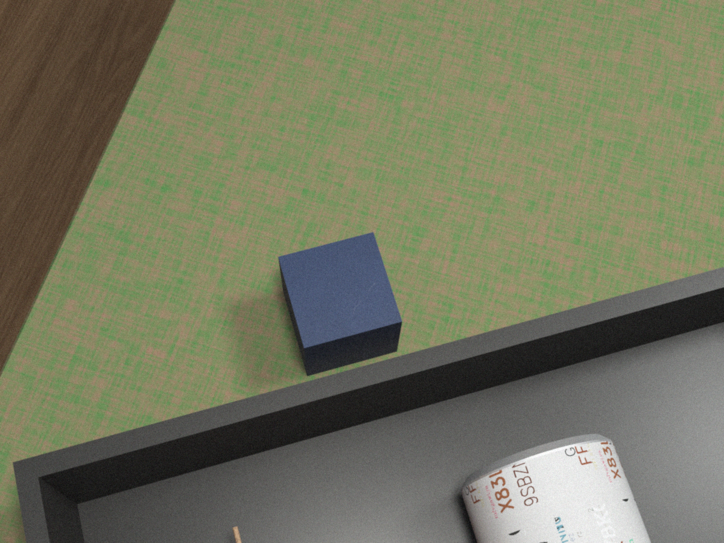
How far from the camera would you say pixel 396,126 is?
23.6 inches
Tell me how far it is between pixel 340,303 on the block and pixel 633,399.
6.4 inches
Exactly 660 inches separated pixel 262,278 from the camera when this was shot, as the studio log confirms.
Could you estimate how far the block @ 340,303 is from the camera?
19.9 inches
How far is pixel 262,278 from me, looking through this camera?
About 22.2 inches, going by the photo. Is 660 inches a typo?
